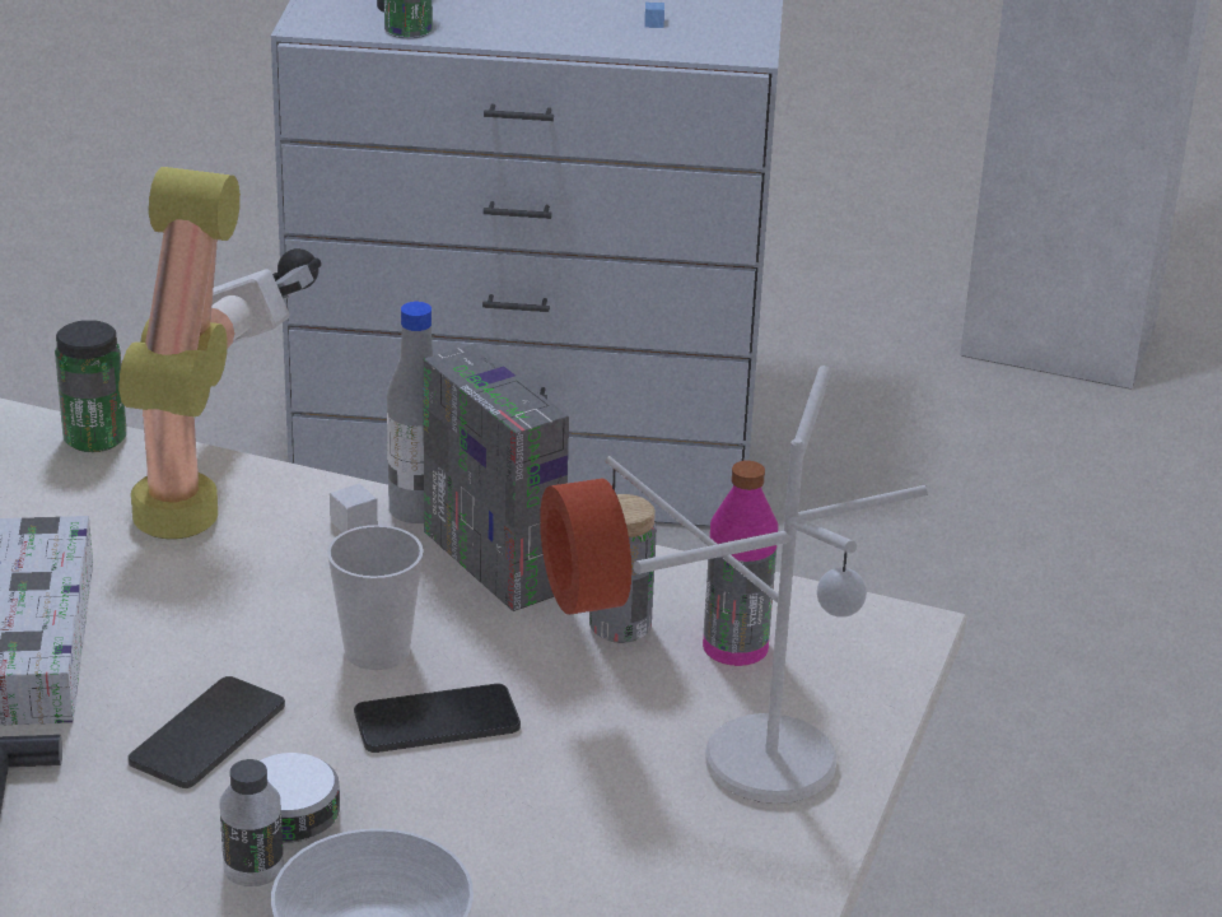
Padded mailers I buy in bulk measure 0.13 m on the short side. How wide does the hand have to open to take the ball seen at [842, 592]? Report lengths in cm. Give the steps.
Depth: about 196.0 cm
Edge pixels: (817, 592), (866, 592)
Apparent size = 866 - 817 = 49 px
Focal length: about 2470 px
Real size = depth * apparent size / focal length = 196.0 * 49 / 2470 = 3.9 cm
